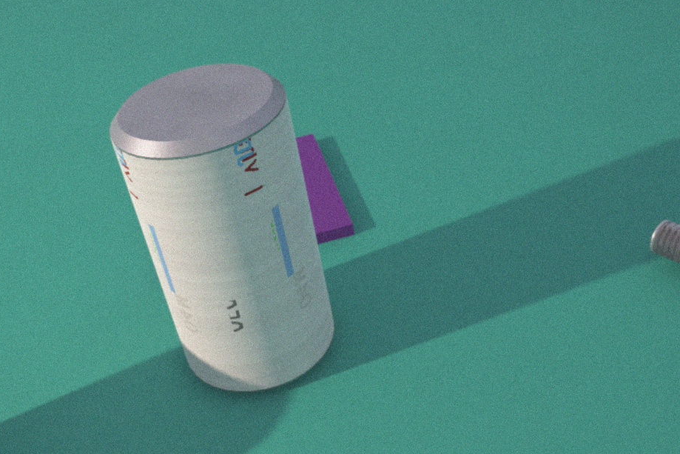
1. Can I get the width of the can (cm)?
6.3
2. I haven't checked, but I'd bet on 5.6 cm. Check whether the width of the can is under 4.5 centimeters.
No
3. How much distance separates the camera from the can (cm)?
31.6
